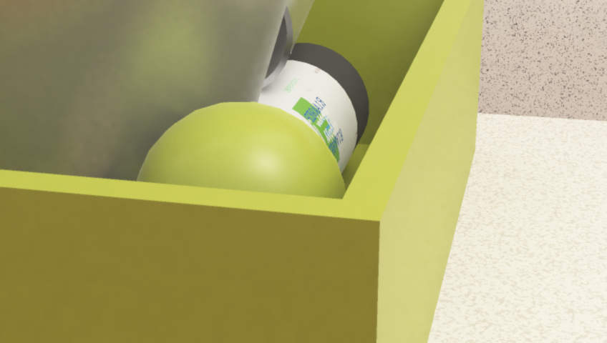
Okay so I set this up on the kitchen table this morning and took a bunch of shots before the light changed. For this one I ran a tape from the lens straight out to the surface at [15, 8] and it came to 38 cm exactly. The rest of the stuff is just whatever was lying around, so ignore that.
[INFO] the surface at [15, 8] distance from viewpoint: 38 cm
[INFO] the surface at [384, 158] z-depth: 35.7 cm
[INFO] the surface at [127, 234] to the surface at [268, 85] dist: 25.8 cm
